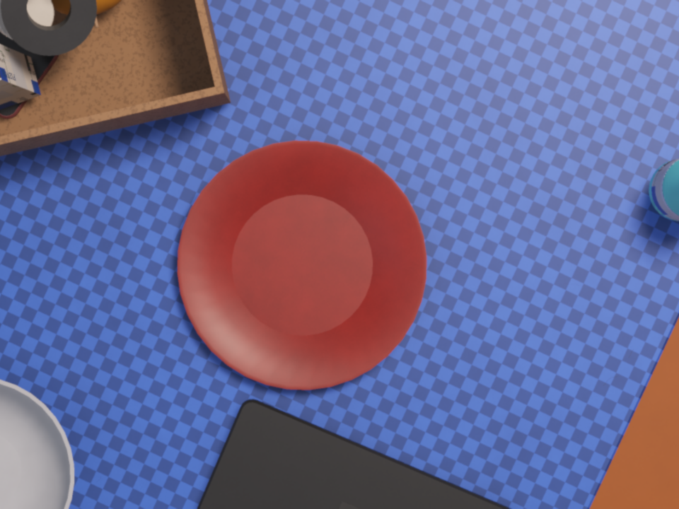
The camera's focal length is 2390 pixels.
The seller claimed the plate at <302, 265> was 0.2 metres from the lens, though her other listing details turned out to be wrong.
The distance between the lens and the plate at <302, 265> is 1.8 metres.
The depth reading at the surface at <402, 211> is 1.8 metres.
